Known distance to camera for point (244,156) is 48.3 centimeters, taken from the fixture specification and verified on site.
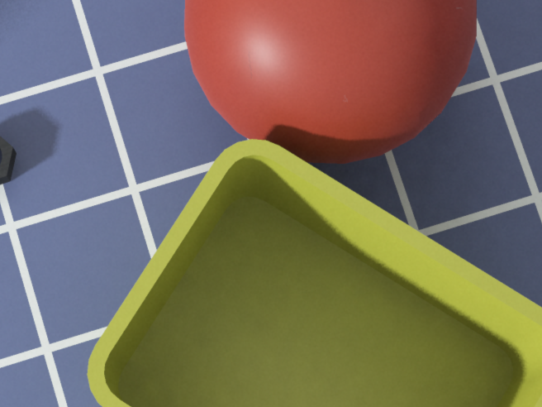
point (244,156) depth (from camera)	48.3 centimeters.
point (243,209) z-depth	55.4 centimeters.
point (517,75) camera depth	57.3 centimeters.
